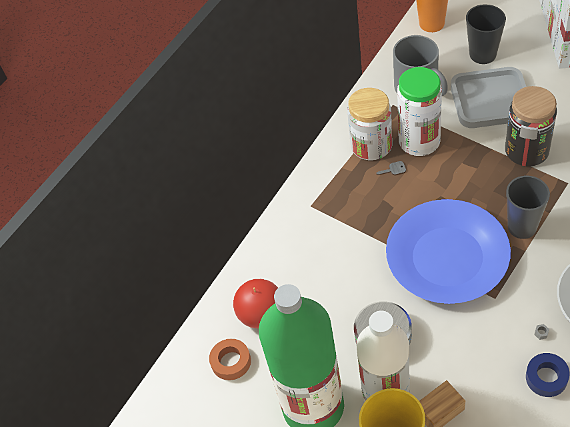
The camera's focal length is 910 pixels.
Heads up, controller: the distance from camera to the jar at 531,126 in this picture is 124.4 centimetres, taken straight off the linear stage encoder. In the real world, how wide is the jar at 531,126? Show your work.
Distance from the camera = 124.4 cm (as stated)
Edge pixels: (508, 122), (553, 130)
Apparent size = √((553 − 508)² + (130 − 122)²) = 46 px
Real size = distance from the camera × apparent size ÷ focal length = 124.4 × 46 ÷ 910 = 6.3 cm
